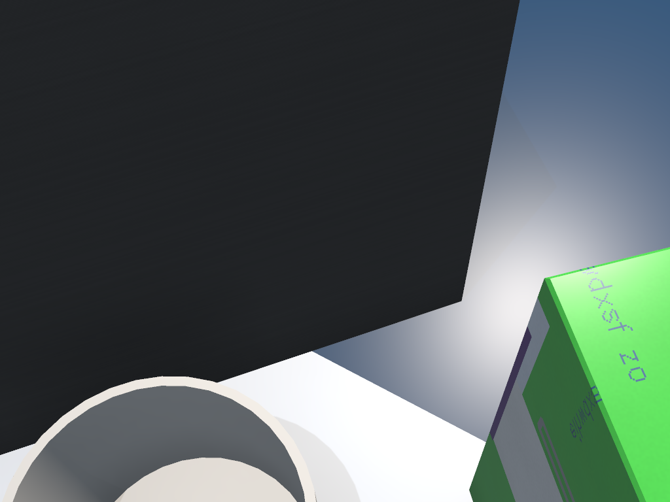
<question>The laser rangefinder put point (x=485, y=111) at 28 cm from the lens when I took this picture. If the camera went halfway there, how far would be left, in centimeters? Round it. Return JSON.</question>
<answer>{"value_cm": 14}</answer>
